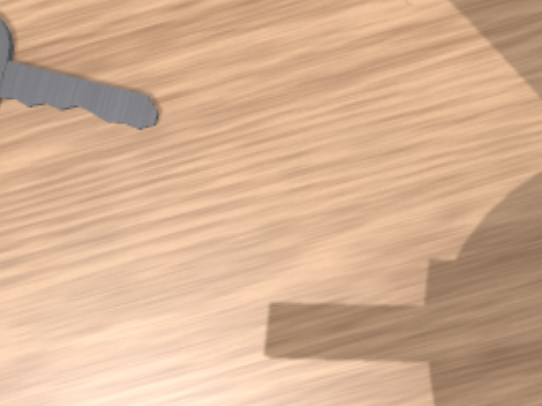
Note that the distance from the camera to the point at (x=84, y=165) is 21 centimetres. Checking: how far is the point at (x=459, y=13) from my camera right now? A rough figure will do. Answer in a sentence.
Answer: It's 20 centimetres away.
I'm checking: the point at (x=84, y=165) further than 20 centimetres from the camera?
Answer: Yes
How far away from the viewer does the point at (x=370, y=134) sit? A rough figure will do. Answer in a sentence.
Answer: The depth is 21 centimetres.
